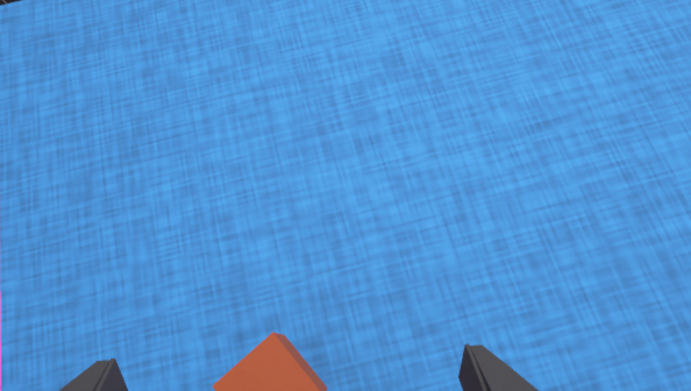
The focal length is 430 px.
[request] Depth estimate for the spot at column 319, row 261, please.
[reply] Close to 21.5 cm.
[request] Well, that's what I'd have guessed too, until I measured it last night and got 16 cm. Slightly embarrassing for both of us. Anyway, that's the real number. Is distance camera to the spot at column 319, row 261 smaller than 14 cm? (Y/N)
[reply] N
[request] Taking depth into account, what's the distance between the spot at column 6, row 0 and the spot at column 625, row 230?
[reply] I get 47.2 cm.
